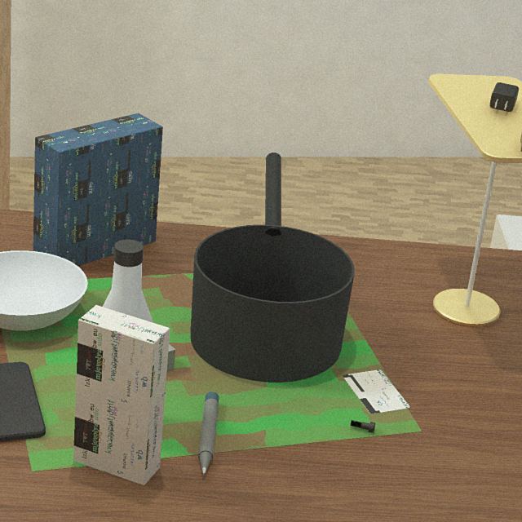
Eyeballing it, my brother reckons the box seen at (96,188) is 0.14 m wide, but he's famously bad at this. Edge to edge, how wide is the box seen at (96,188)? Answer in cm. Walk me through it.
Distance ≈ 185.8 cm
Edge pixels: (35, 188), (158, 190)
Size in the image = √((158 − 35)² + (190 − 188)²) = 123 px
Focal length ≈ 1370 px
Physical size = distance × size in the image / focal length = 185.8 × 123 / 1370 = 16.7 cm
